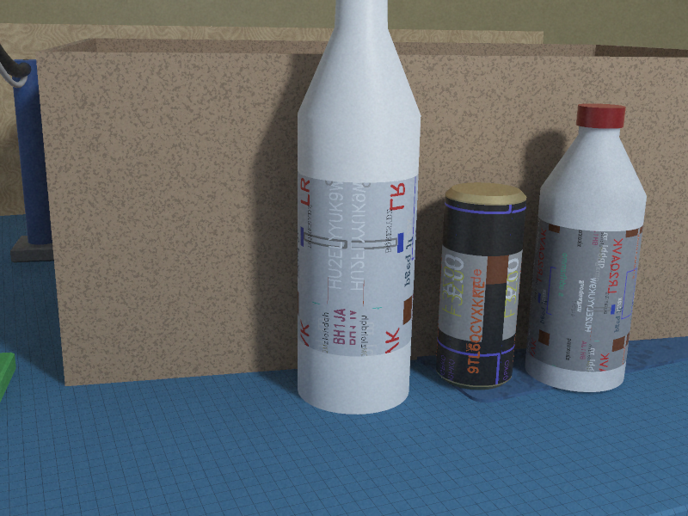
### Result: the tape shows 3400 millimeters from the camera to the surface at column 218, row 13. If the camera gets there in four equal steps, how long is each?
850 millimeters

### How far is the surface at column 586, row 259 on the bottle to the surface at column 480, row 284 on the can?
80 millimeters

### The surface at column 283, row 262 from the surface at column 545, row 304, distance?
204 millimeters

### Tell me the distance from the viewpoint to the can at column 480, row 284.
584 millimeters

